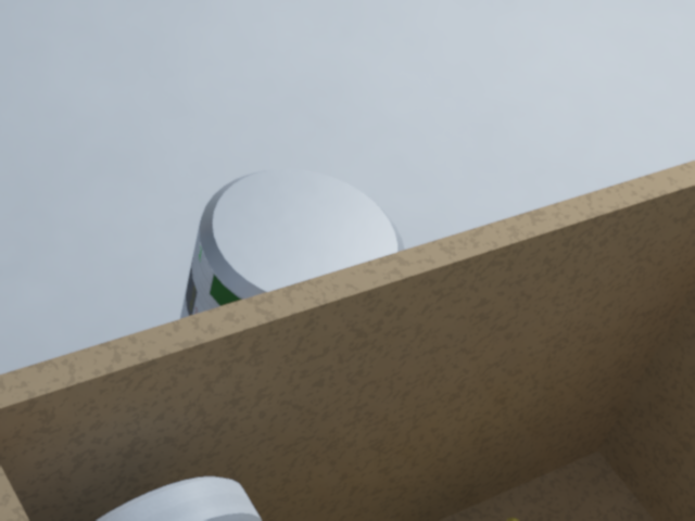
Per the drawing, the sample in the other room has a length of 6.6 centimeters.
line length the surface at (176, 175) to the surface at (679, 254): 25.9 centimeters.
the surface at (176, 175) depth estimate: 66.2 centimeters.
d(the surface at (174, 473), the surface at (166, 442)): 1.9 centimeters.
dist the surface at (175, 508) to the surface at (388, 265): 9.6 centimeters.
